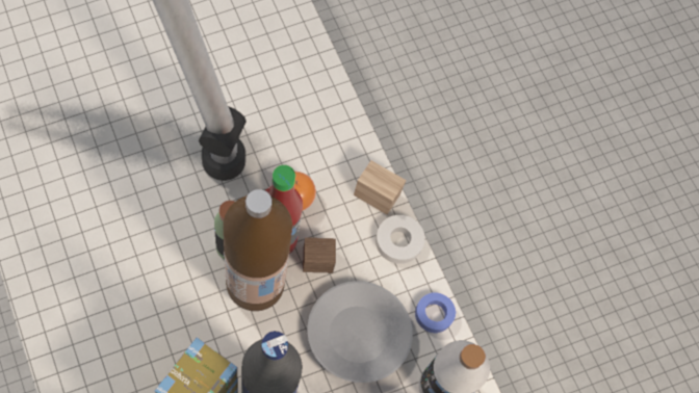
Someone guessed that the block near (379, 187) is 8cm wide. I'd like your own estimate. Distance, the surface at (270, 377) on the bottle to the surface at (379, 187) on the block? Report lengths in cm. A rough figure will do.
40cm
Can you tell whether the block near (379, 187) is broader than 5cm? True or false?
True
